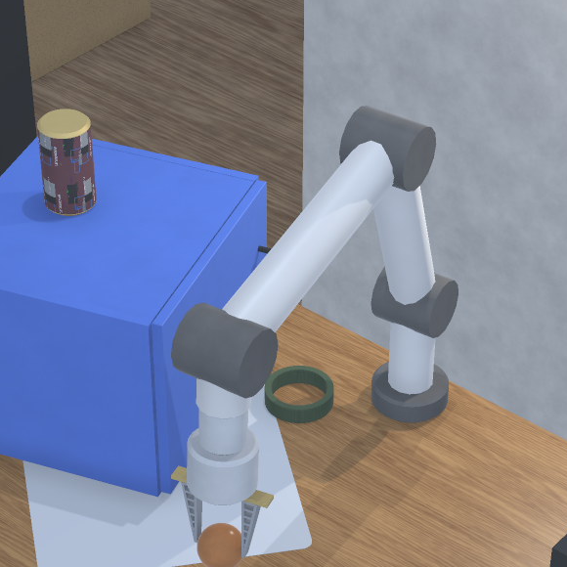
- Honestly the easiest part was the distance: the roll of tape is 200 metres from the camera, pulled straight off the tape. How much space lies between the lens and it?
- That 200 metres doesn't fit this picture. I'd estimate 2.57 metres.
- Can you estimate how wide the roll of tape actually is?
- 0.09 metres
